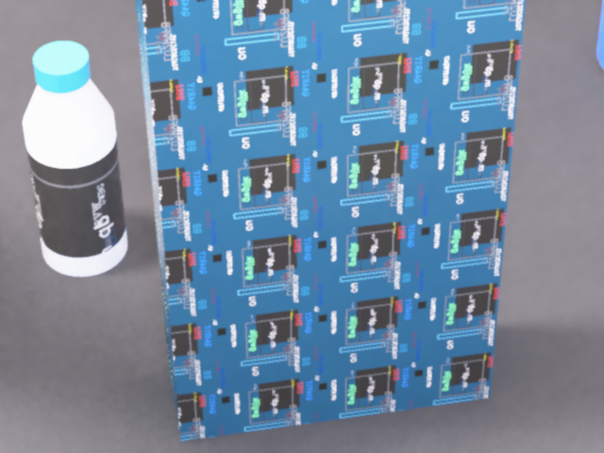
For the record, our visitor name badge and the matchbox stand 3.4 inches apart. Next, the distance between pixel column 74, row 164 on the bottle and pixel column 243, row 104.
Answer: About 8.4 inches
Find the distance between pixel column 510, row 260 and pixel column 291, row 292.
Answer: About 8.2 inches
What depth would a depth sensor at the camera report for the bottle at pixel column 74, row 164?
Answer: About 39.5 inches
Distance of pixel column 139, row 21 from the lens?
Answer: About 32.5 inches
